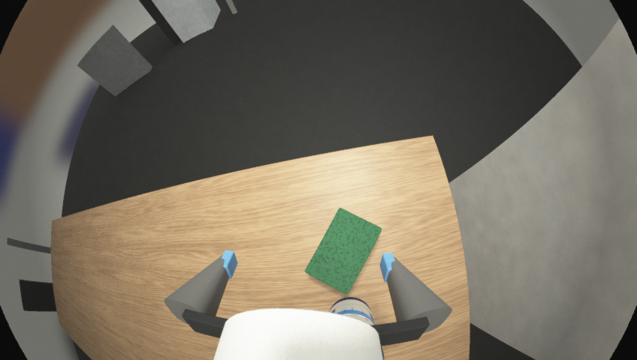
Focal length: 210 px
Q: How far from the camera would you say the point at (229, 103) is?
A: Roughly 141.8 centimeters
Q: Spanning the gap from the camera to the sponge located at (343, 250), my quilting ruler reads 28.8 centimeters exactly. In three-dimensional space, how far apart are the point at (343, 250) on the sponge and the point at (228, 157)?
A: Roughly 123.4 centimeters
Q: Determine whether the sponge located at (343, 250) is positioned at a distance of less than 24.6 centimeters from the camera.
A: No
